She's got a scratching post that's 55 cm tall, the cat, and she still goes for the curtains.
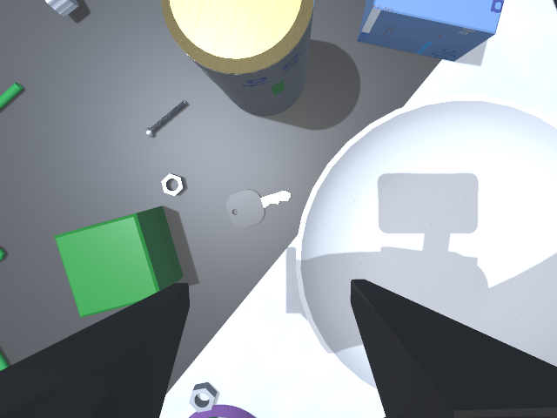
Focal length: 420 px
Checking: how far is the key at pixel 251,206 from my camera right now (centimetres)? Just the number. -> 28
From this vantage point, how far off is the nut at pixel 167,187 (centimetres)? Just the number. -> 27.9
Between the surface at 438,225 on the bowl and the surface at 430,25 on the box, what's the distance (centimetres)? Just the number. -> 12.2
